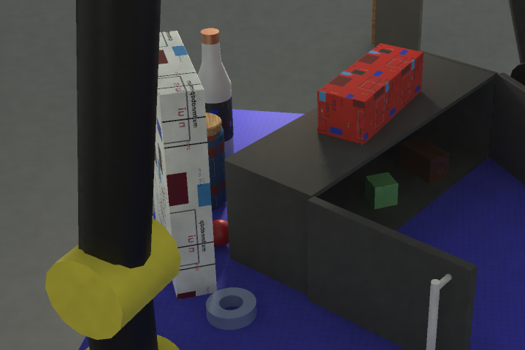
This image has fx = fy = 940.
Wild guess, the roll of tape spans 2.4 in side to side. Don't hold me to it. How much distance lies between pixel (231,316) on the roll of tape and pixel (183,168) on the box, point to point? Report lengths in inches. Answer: 8 in
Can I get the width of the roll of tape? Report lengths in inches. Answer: 2.5 in
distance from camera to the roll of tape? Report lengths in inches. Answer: 48.3 in
